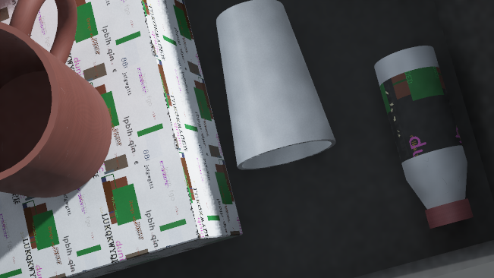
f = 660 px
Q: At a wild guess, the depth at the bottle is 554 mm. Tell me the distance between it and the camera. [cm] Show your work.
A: Actual size ≈ 4.2 cm
Edge pixels: (396, 145), (456, 128)
Size in pixels = √((456 − 396)² + (145 − 128)²) = 62 px
Depth = focal length × actual size ÷ size in pixels = 660 × 4.2 ÷ 62 = 44.7 cm
